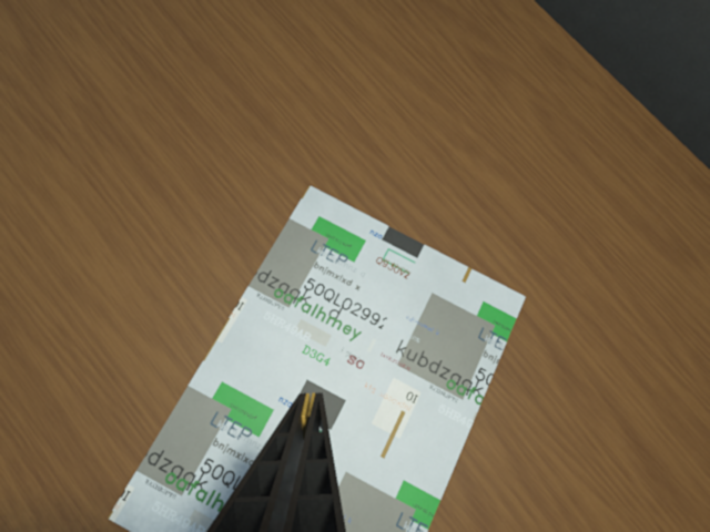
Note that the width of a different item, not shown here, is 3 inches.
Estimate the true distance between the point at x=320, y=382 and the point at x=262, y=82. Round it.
11 inches

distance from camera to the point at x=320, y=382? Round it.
16 inches

